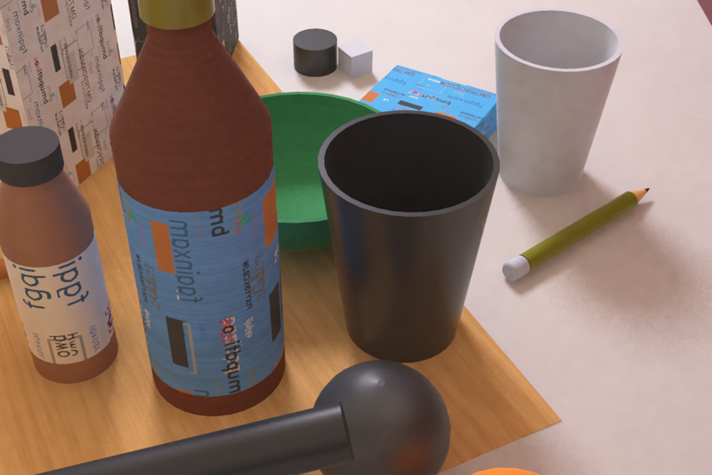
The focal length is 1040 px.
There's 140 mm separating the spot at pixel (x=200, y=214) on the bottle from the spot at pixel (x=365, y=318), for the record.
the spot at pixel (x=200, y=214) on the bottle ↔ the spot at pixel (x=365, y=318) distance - 140 mm.
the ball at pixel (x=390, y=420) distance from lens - 483 mm.
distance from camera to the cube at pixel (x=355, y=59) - 830 mm.
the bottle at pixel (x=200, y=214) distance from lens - 478 mm.
